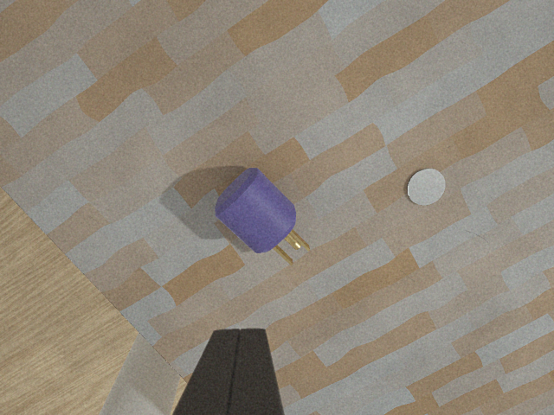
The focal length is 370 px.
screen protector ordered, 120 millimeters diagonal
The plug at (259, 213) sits 186 millimeters from the camera.
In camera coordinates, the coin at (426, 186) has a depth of 222 millimeters.
